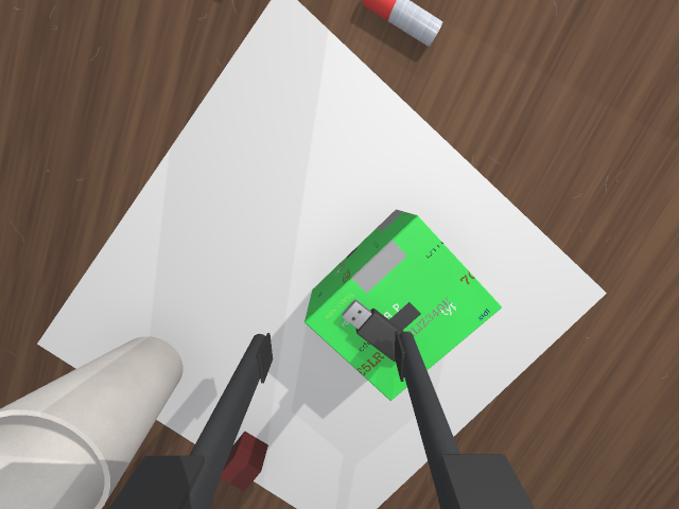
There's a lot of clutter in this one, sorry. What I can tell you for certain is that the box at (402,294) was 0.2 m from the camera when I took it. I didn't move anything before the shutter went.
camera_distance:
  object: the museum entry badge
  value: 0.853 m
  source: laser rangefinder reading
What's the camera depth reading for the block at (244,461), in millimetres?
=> The camera is 279 millimeters from the block at (244,461).
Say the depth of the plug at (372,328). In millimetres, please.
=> Depth: 194 millimeters.
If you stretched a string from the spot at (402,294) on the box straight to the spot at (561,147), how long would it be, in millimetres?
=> It comes to 197 millimeters.
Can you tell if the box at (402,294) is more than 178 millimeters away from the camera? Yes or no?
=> Yes
